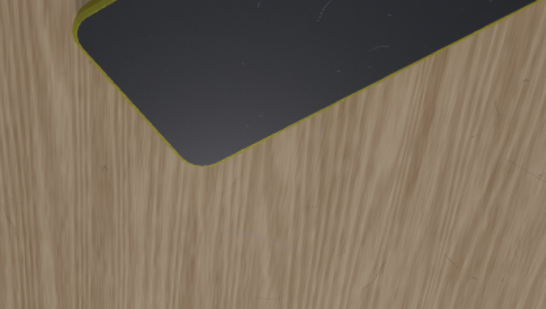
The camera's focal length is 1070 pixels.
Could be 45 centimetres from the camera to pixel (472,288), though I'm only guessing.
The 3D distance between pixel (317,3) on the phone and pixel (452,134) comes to 7.9 centimetres.
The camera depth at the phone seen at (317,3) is 35.2 centimetres.
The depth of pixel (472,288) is 44.2 centimetres.
